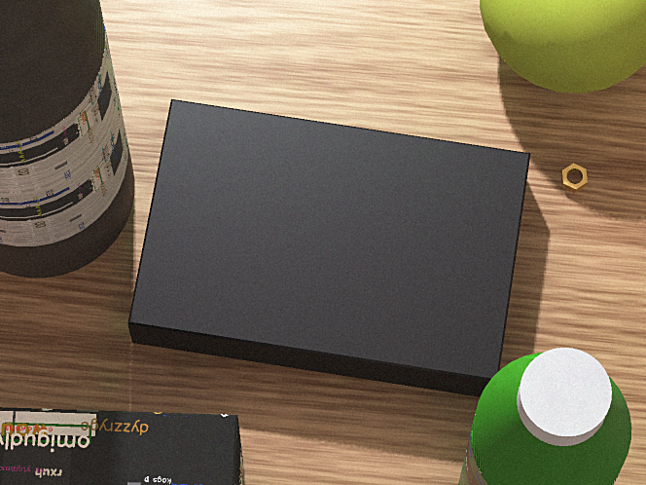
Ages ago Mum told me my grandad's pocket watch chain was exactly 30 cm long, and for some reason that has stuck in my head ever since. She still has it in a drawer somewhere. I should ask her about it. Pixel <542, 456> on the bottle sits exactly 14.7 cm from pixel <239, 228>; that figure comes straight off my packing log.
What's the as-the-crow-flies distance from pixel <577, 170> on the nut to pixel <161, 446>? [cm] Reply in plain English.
17.1 cm
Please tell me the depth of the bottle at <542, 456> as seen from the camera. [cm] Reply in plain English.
Depth: 66.2 cm.
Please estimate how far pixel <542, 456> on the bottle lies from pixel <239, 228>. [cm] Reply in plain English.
It comes to 14.7 cm.
